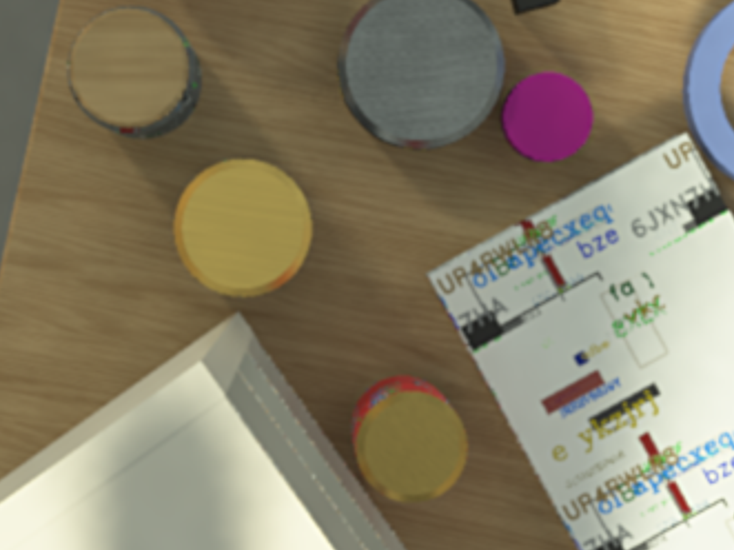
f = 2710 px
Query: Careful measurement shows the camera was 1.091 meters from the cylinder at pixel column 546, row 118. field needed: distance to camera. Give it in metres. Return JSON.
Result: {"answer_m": 1.091}
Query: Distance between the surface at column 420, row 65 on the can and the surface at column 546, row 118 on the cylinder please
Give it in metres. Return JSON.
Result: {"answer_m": 0.056}
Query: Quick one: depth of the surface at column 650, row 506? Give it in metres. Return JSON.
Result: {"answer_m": 1.086}
